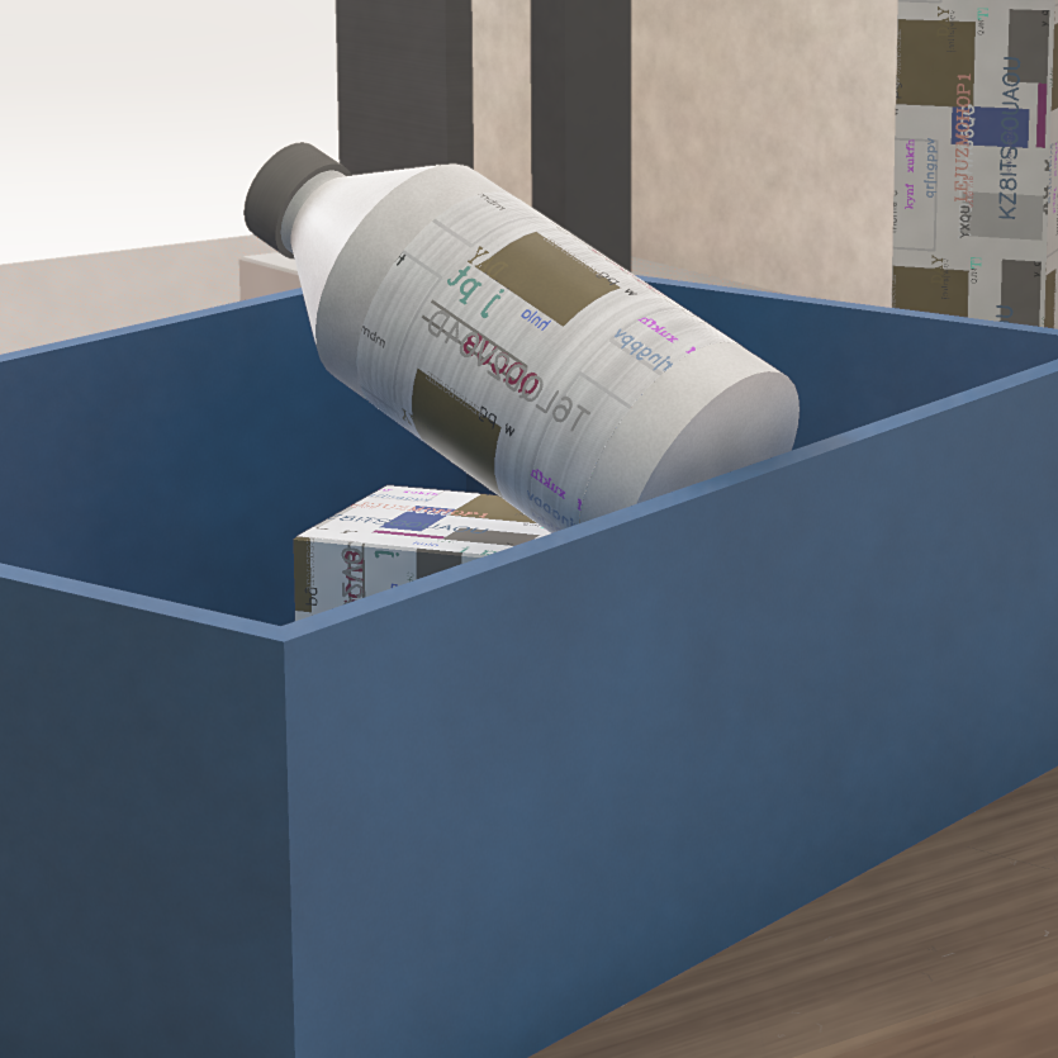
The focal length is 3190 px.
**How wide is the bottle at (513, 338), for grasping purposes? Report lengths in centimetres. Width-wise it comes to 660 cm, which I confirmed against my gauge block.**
That 660 cm doesn't fit this picture. I'd estimate 6.7 cm.

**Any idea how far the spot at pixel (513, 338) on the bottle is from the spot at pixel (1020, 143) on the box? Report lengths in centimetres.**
About 41.1 cm

